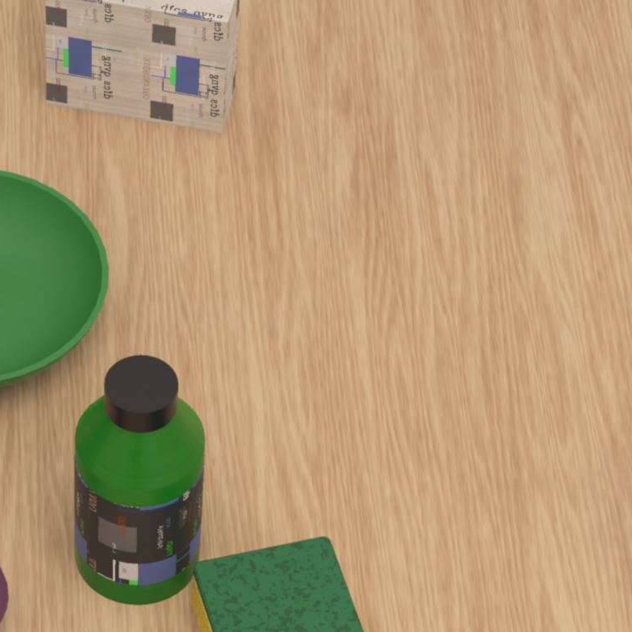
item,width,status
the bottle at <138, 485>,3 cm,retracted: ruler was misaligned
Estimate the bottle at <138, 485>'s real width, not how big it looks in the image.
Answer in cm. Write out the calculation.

Distance ≈ 142.0 cm
Edge pixels: (74, 480), (202, 480)
Size in the image = 202 - 74 = 128 px
Focal length ≈ 3450 px
Physical size = distance × size in the image / focal length = 142.0 × 128 / 3450 = 5.3 cm
